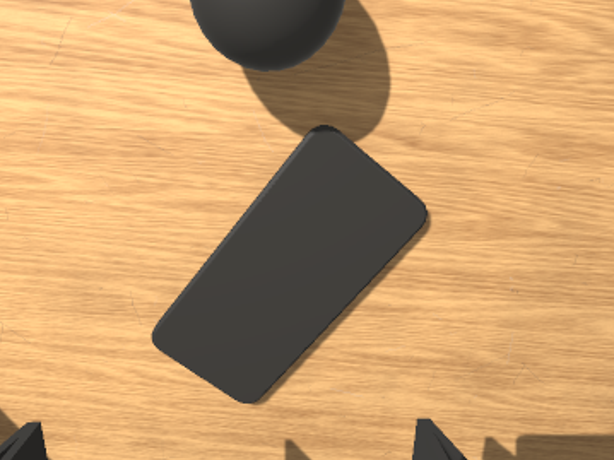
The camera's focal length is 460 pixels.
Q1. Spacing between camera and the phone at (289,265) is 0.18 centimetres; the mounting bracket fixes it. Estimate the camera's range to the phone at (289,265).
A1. Roughly 22.3 centimetres. The 0.18 centimetres figure must have the wrong number or unit.

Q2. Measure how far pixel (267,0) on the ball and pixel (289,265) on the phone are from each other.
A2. 11.7 centimetres.

